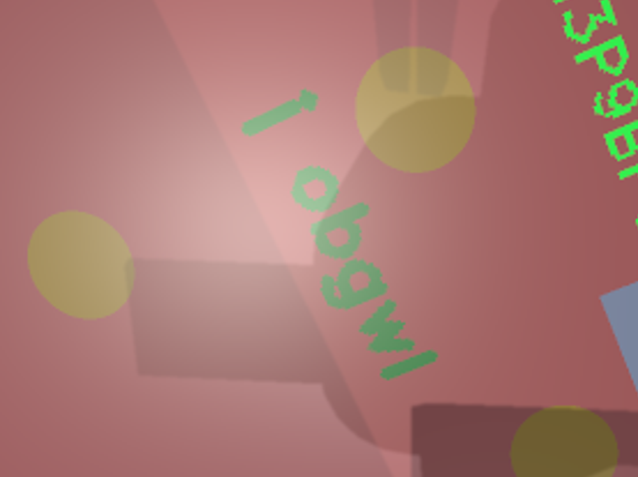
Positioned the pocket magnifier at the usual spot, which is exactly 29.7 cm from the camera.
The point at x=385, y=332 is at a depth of 12.2 cm.
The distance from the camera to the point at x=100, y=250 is 13 cm.
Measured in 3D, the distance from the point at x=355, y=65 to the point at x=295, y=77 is 0.9 cm.
